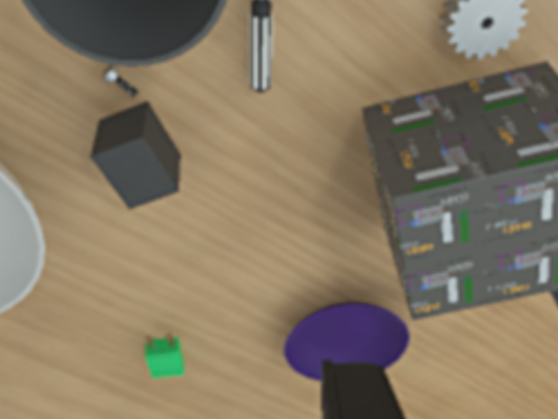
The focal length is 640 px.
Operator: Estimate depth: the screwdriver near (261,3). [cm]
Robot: 36.9 cm
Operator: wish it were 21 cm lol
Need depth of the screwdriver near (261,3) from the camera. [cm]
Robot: 36.9 cm
